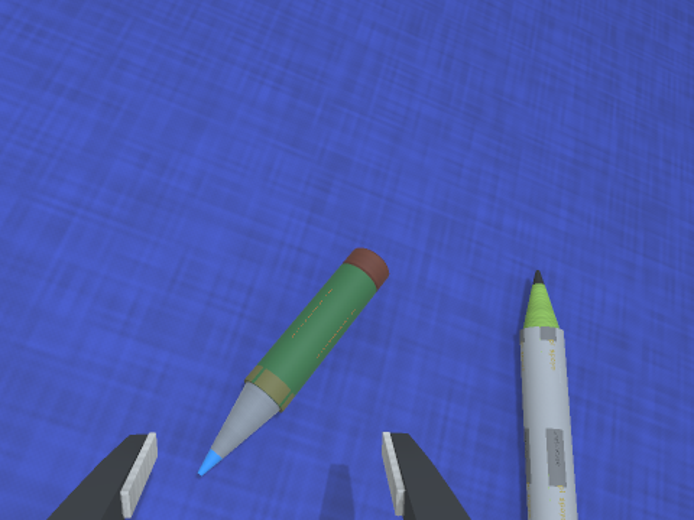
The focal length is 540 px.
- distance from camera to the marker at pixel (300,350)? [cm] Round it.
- about 19 centimetres
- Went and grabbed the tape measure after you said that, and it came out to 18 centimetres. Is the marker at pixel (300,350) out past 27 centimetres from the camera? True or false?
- false
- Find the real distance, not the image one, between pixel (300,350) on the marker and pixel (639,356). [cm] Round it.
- about 16 centimetres
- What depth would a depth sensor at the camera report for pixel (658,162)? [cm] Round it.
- about 29 centimetres
